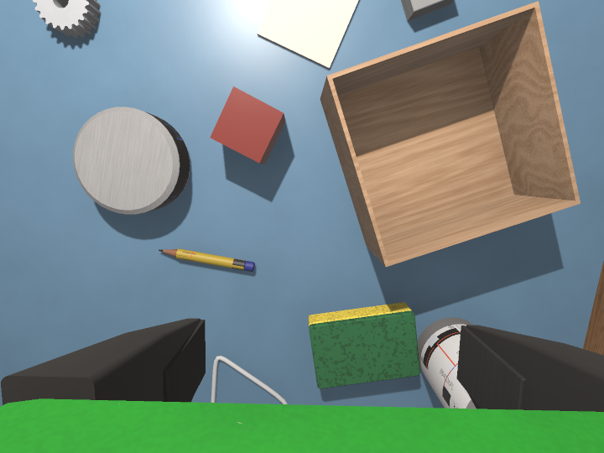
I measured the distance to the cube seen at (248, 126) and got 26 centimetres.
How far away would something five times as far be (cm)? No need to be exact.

130 centimetres

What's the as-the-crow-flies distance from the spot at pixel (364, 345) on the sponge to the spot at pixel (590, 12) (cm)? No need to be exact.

35 centimetres

